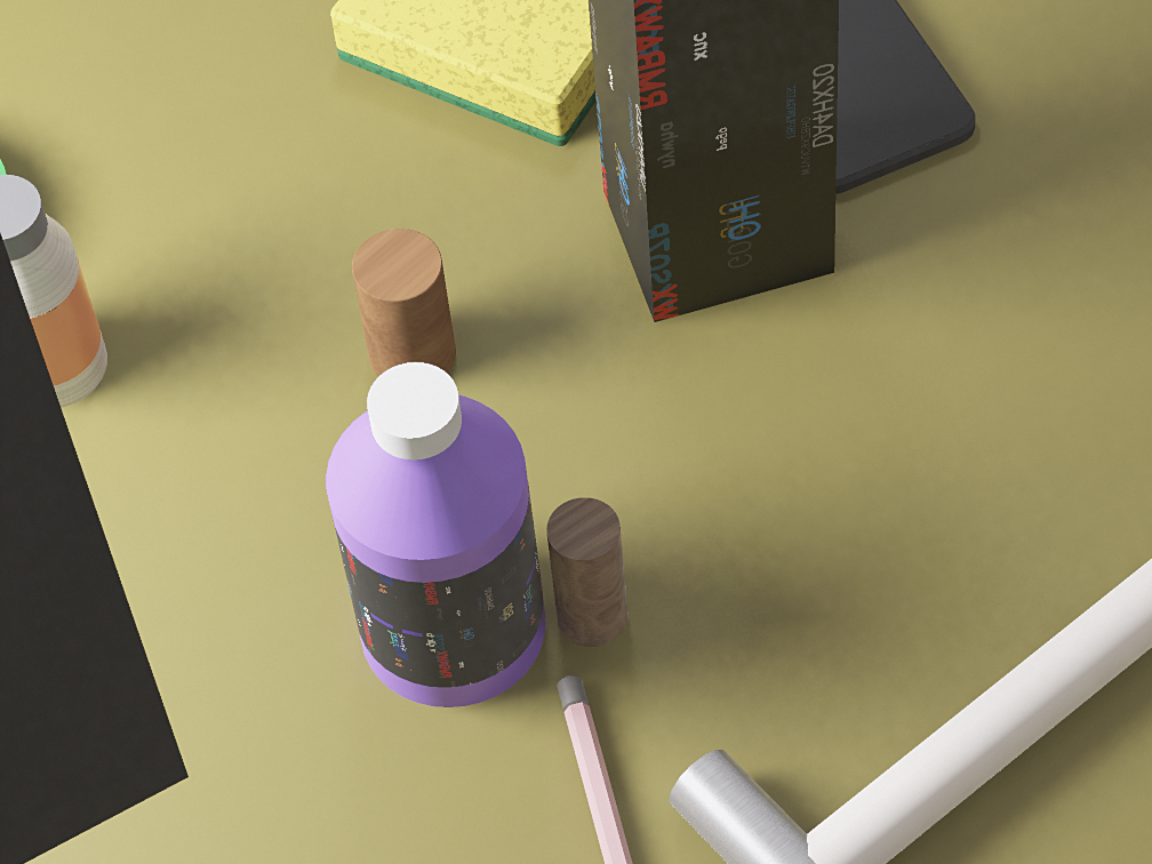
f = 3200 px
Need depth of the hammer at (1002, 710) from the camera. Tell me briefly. Along the camera's viewing axis, the hammer at (1002, 710) is 1124 mm out.
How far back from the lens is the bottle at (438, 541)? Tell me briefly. The camera is separated from the bottle at (438, 541) by 1069 mm.
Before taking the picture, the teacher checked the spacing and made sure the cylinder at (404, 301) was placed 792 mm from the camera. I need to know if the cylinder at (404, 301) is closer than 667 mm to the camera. no
